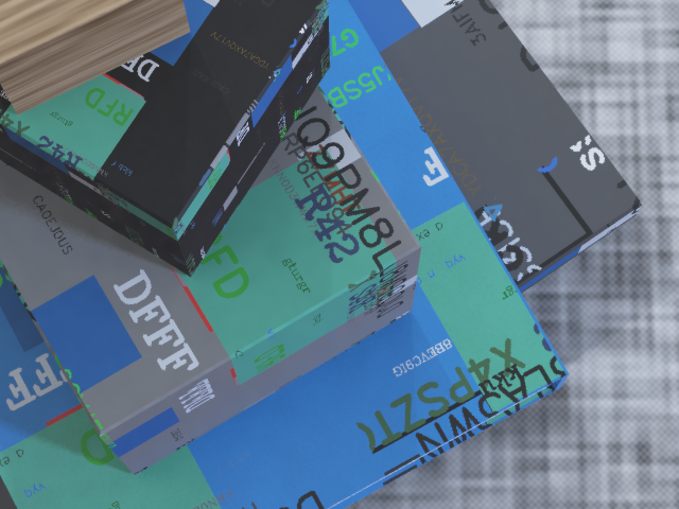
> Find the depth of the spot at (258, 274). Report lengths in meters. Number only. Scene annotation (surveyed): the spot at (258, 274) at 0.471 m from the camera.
0.471
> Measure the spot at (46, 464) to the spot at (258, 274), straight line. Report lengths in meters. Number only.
0.108
